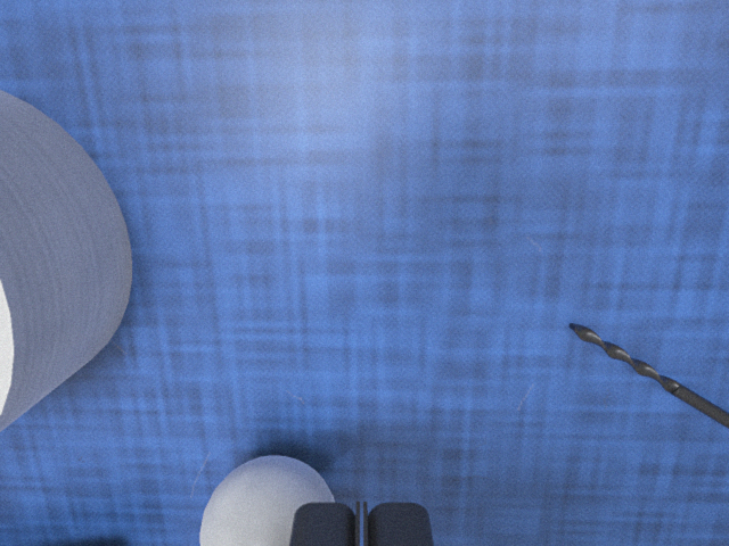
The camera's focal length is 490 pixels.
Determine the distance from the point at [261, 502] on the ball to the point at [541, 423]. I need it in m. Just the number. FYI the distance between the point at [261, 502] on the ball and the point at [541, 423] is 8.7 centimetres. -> 0.087
